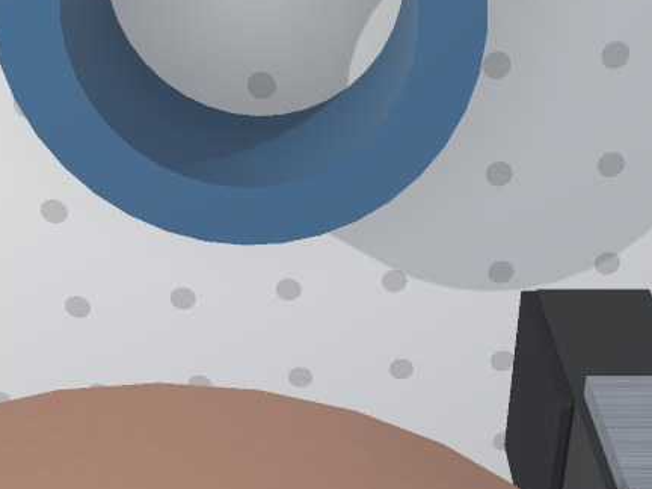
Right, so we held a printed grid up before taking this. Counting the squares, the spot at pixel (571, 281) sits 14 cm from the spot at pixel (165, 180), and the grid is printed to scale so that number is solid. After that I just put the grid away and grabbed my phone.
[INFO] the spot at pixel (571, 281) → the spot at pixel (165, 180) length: 14 cm
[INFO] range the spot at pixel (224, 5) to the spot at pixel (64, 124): 6.4 cm
